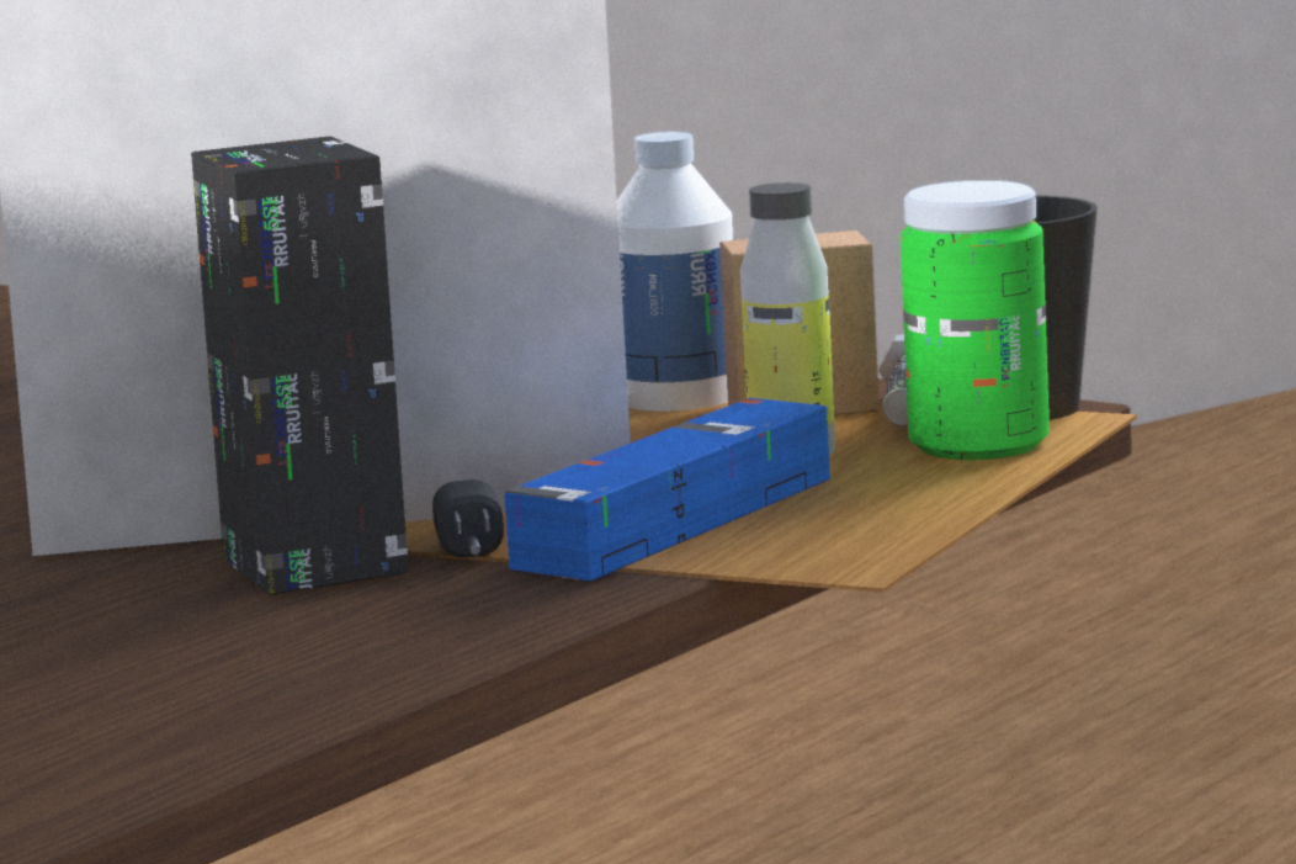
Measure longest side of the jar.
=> Around 0.13 meters long.
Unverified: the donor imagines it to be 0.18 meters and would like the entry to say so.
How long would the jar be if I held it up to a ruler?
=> Around 0.13 meters long.
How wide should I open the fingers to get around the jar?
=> It measures about 0.07 meters.
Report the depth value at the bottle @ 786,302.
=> I'd say 1.88 meters.
